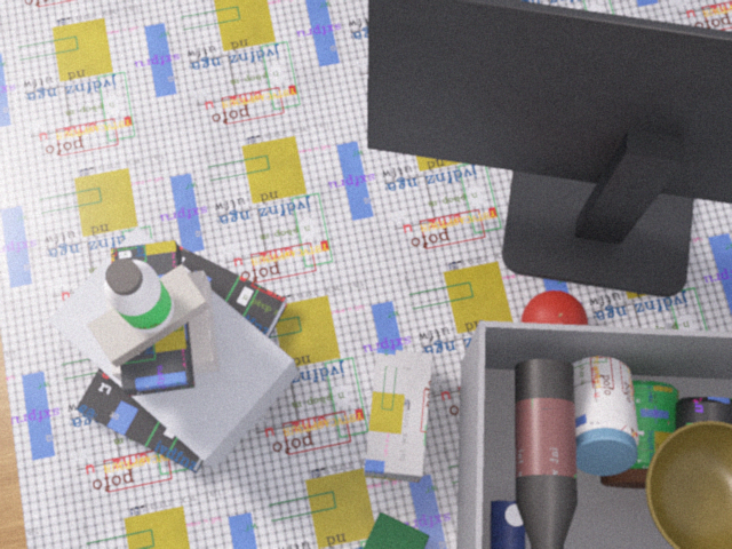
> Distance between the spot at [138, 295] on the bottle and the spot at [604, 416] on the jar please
About 0.473 m.
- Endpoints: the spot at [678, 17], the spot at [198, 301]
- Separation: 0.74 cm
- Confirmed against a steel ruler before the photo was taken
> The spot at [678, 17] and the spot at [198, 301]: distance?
Roughly 0.744 m. The 0.74 cm figure must have the wrong number or unit.
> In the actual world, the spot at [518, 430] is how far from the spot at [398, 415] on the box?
About 0.15 m.
